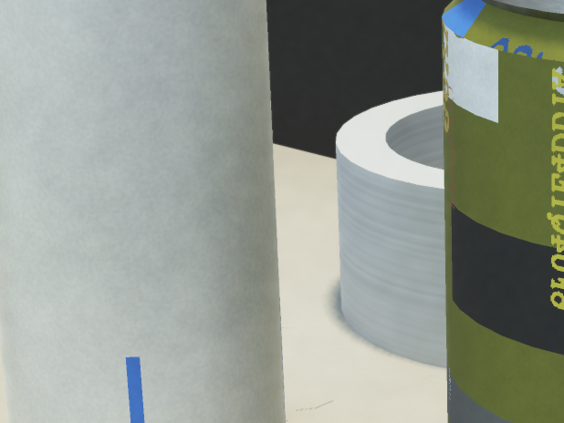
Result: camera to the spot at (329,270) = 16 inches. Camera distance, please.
16 inches.
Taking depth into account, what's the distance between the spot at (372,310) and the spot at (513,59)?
Around 5.5 inches.
